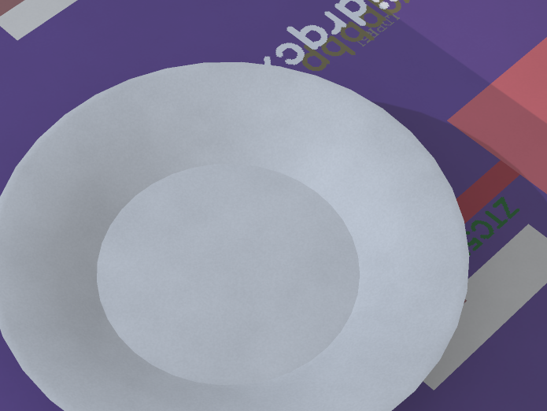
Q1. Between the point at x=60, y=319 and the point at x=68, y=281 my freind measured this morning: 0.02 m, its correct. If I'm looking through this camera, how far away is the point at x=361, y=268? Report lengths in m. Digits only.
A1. 0.576

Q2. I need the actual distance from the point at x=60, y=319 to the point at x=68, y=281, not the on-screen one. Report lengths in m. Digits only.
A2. 0.02

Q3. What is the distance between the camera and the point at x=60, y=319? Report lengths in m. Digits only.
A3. 0.548

